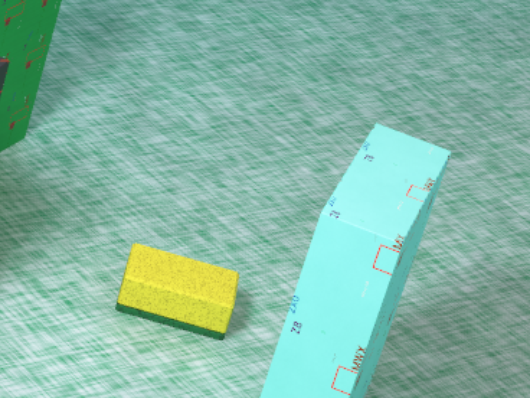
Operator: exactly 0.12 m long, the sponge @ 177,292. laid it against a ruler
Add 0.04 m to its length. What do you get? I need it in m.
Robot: 0.16
